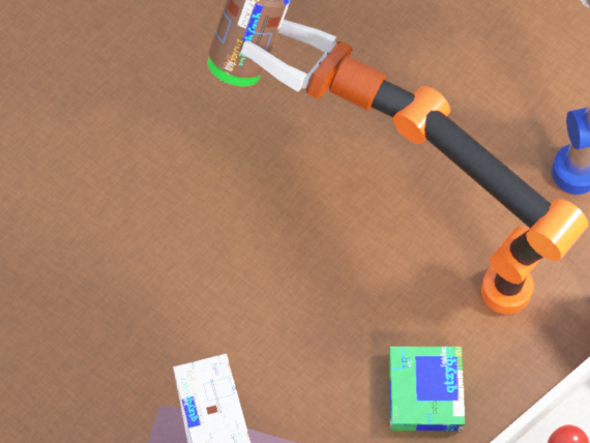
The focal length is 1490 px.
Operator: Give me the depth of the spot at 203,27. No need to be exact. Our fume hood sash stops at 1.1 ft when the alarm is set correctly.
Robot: Roughly 8 ft.
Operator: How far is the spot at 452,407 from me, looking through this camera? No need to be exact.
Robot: Roughly 7 ft from the viewpoint.
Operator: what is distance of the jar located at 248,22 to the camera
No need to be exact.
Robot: About 7 ft.
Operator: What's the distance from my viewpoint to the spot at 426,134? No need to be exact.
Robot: 7 ft, roughly.
